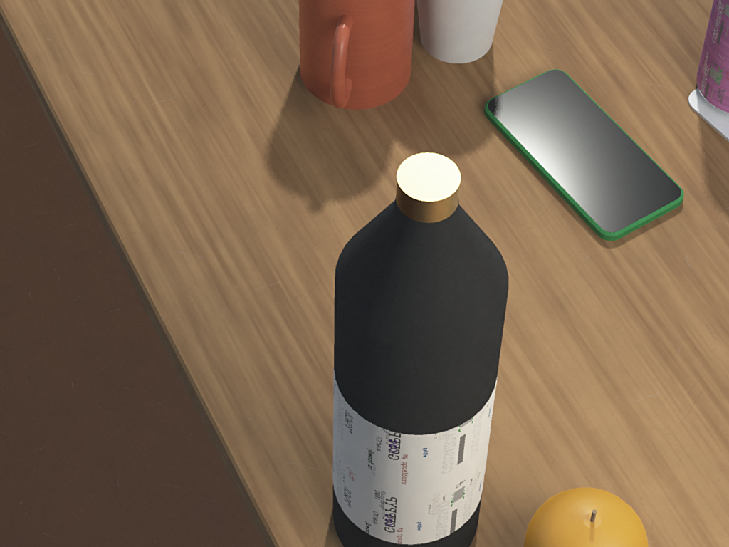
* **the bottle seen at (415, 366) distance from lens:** 92 centimeters.
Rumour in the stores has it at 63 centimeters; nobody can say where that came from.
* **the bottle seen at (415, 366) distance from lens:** 92 centimeters.
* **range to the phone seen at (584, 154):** 129 centimeters.
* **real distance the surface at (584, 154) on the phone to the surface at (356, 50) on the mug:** 17 centimeters.
